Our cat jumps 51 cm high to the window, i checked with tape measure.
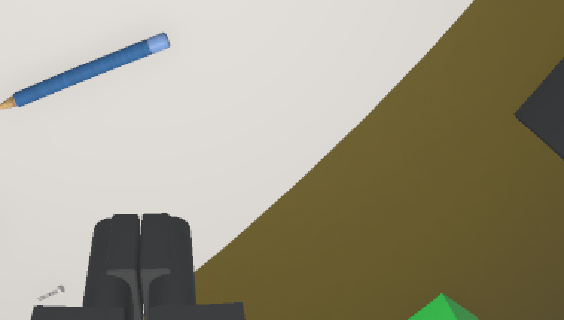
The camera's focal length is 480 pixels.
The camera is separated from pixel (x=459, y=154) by 176.1 cm.
